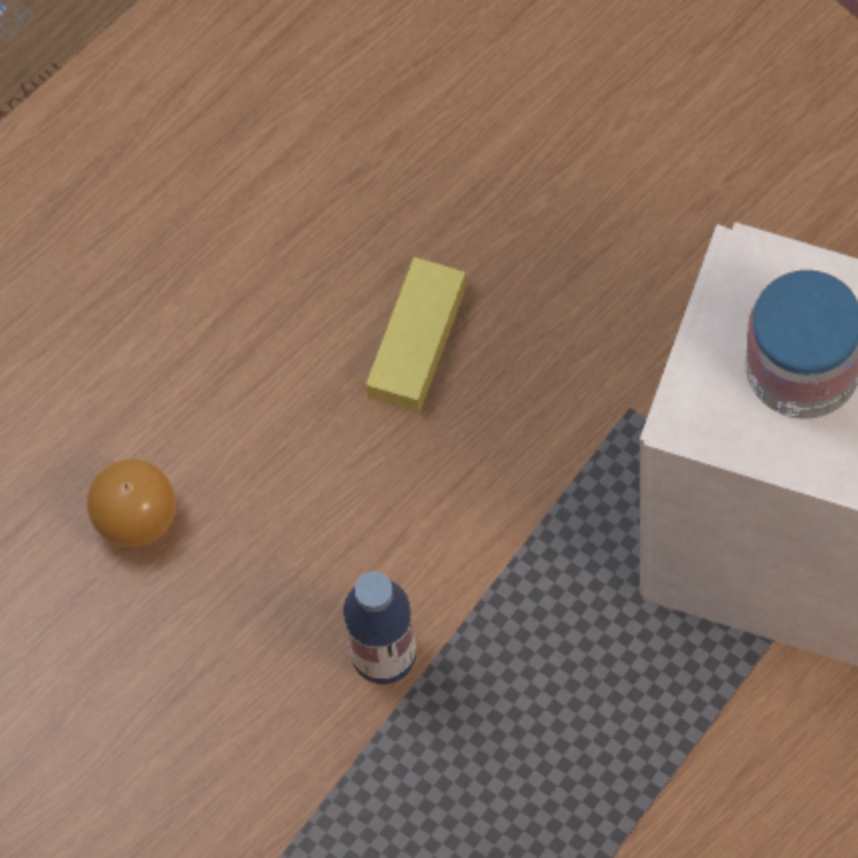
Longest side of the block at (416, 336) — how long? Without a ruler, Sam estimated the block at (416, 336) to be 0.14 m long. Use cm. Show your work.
Depth ≈ 373.9 cm
Opposite edges: (391, 402), (441, 268)
Apparent span = √((441 - 391)² + (402 - 268)²) = 143 px
Focal length ≈ 4370 px
Actual span = depth × apparent span / focal length = 373.9 × 143 / 4370 = 12.2 cm
